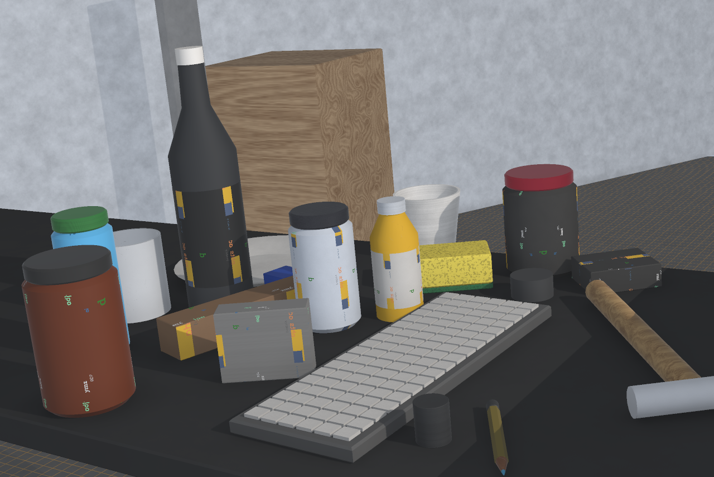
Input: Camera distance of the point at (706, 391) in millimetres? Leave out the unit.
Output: 885
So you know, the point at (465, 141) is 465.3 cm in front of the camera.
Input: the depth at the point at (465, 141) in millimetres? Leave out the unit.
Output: 4653
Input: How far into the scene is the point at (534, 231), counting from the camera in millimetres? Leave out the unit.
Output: 1218
